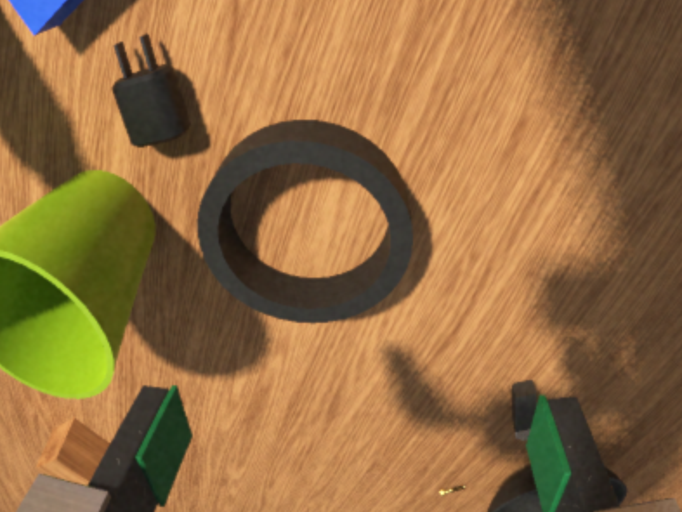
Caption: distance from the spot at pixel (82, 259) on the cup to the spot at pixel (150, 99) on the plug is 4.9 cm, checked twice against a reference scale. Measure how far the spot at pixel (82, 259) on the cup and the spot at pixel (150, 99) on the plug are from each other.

4.9 cm

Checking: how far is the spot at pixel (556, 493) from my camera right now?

6.6 cm

